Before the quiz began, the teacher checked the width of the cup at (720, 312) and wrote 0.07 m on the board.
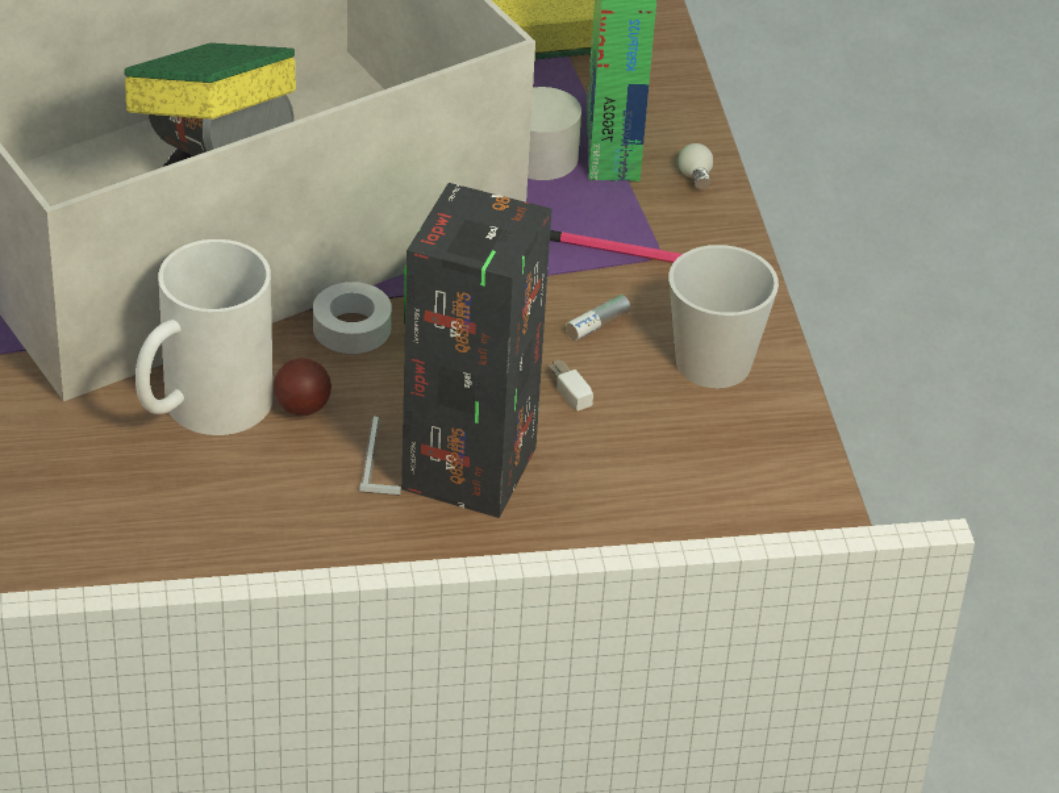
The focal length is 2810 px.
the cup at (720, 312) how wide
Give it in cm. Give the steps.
Physical size ~ 7.0 cm (your figure)
No estimate is needed, so the answer is 7.0 cm.
